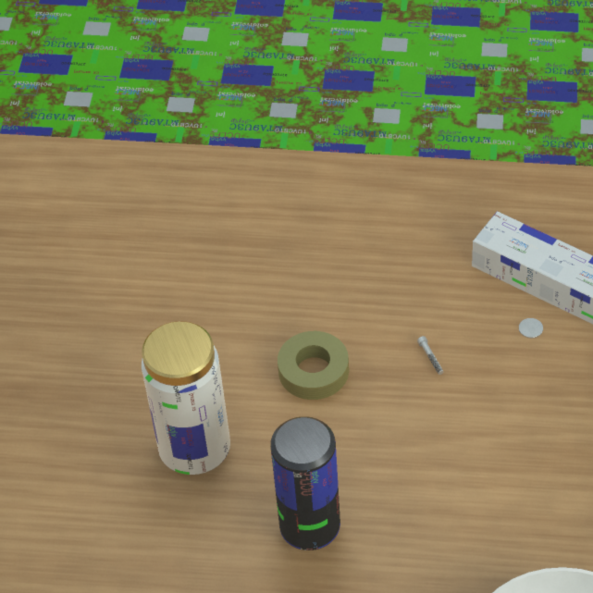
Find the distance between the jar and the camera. 4.8 feet
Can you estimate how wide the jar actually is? 0.2 feet
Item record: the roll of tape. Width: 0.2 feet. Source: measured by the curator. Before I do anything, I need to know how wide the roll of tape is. 0.2 feet
